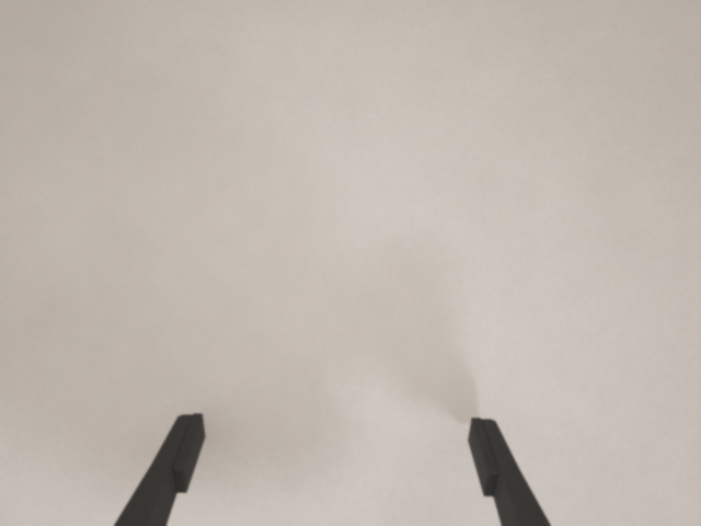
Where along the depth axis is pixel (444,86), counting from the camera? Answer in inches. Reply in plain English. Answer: Pixel (444,86) has a depth from the camera of 5.4 inches.
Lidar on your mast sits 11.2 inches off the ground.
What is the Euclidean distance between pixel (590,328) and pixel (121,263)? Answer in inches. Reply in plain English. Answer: The Euclidean distance from pixel (590,328) to pixel (121,263) measures 4.6 inches.
